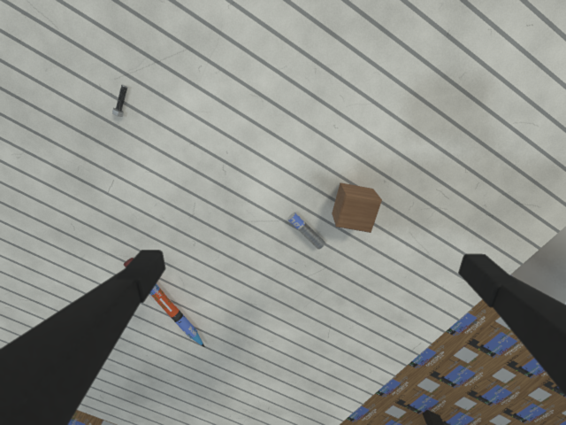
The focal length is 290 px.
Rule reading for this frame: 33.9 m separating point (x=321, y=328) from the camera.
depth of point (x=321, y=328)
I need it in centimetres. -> It looks closer to 33.9 centimetres, so I'd double-check that 33.9 m.
